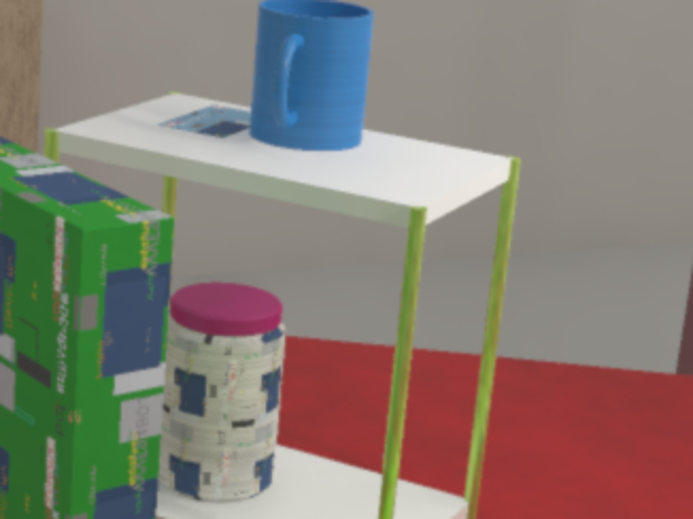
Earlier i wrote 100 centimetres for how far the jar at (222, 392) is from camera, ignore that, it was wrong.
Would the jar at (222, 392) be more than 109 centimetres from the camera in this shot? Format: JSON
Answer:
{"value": true}
